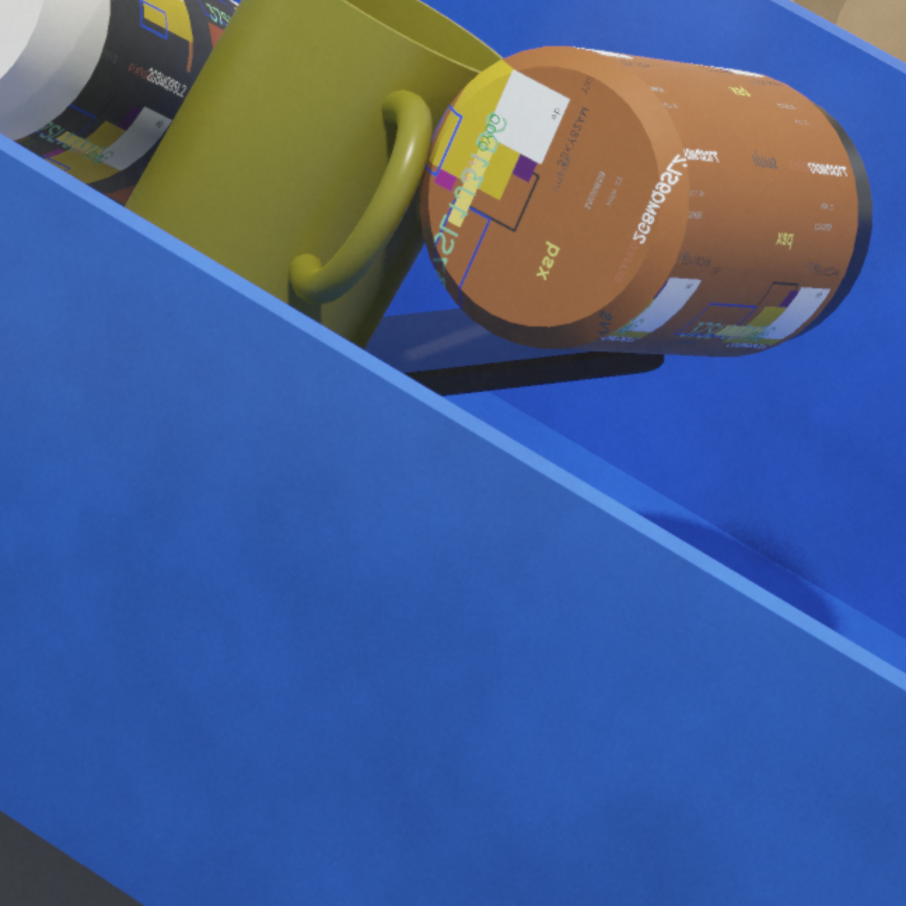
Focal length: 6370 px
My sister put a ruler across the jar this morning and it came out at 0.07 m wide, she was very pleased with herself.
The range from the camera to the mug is 1.55 m.
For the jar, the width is 0.07 m.
